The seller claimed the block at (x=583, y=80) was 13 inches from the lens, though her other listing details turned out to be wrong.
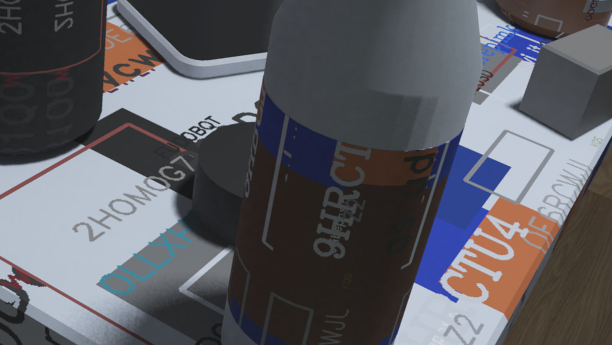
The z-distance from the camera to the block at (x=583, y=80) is 13.8 inches.
